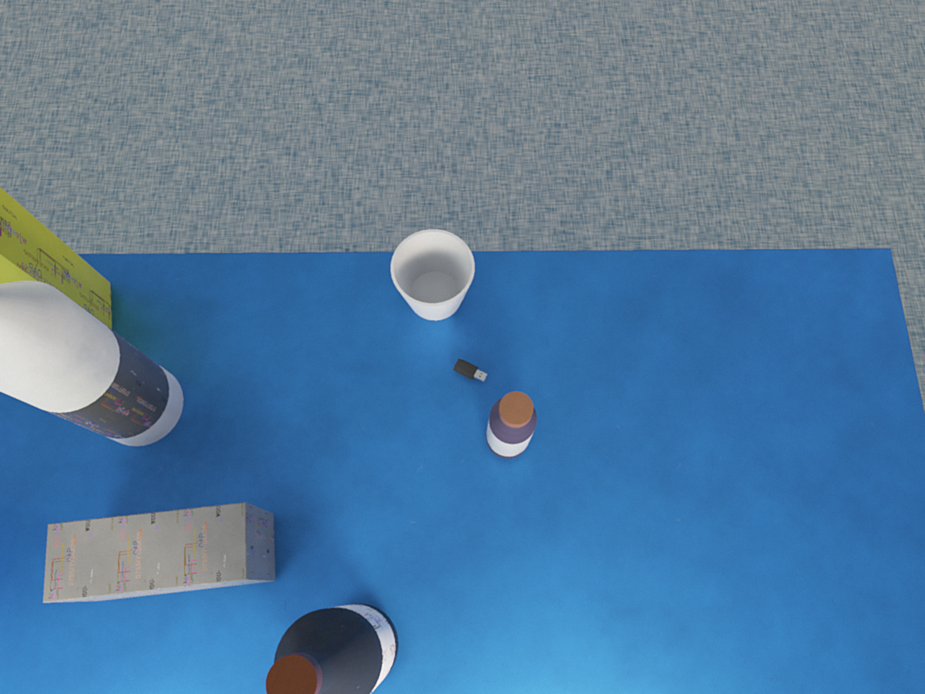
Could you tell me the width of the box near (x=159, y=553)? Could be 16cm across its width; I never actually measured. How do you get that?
Distance from the camera ≈ 64.2 cm
Edge pixels: (153, 513), (162, 593)
Span in the image = √((162 − 153)² + (593 − 513)²) = 81 px
Focal length ≈ 740 px
Physical span = distance from the camera × span in the image ÷ focal length = 64.2 × 81 ÷ 740 = 7.0 cm
